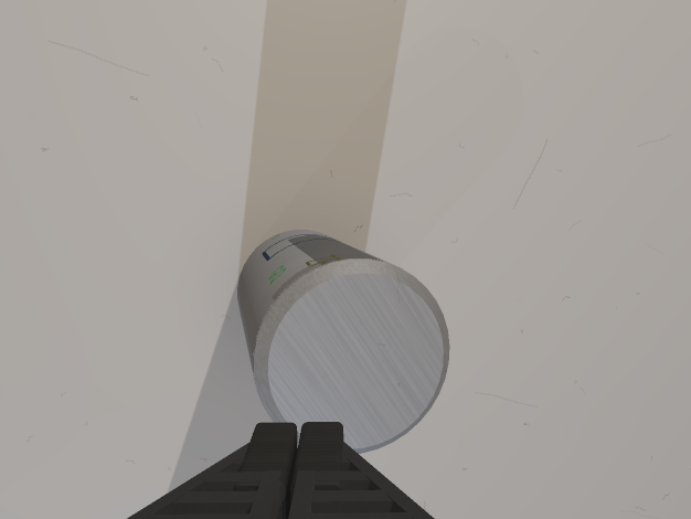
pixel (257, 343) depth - 16.5 centimetres.
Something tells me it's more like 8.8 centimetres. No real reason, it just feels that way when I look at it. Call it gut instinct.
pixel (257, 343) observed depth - 16.5 centimetres.
